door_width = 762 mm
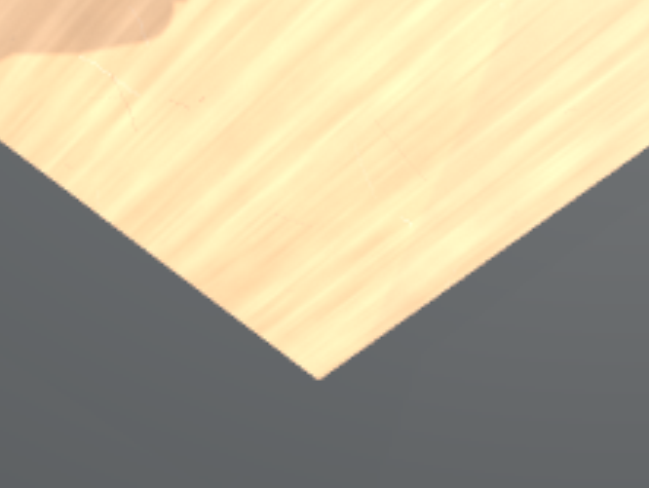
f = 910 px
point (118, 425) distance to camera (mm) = 1422
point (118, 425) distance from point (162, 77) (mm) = 1098
